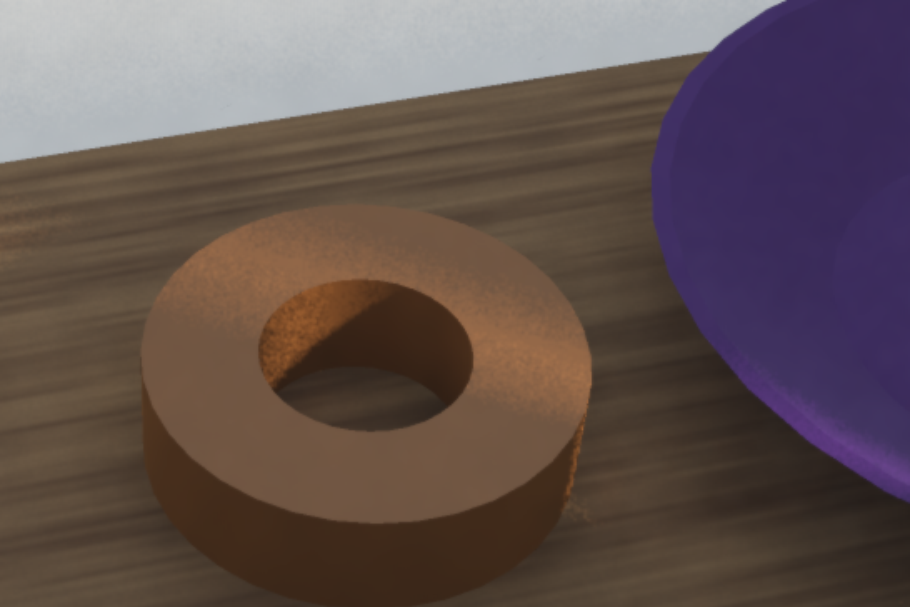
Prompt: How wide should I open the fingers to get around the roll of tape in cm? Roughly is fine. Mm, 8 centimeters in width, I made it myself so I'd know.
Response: That's given as 8 centimeters.

